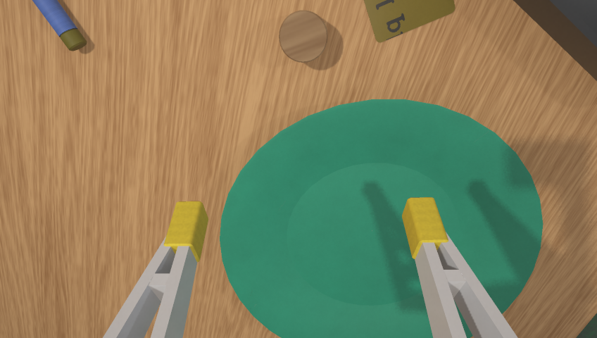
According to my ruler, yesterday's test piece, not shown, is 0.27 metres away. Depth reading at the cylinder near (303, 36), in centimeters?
21.7 centimetres
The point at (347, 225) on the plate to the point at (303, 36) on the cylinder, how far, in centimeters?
16 centimetres
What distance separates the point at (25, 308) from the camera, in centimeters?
36.8 centimetres
